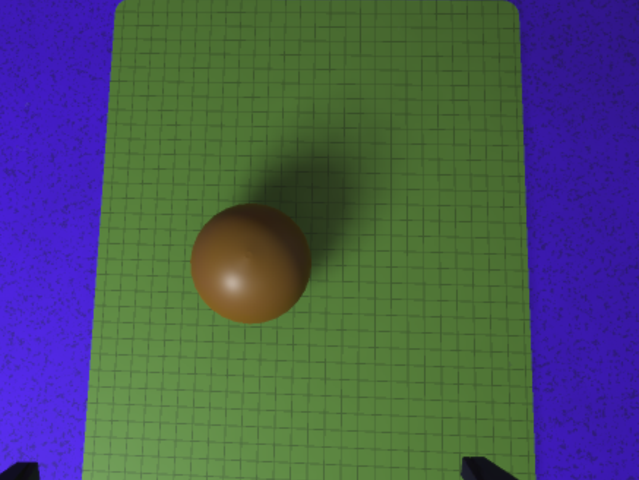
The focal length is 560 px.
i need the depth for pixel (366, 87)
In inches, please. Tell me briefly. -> The camera is 14 inches from pixel (366, 87).
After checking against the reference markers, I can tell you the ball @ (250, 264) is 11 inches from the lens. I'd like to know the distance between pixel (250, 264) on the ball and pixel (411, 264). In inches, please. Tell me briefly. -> It comes to 5 inches.
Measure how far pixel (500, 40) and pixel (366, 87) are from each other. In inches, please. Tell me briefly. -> I get 4 inches.
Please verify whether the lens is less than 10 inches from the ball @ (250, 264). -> Nope.
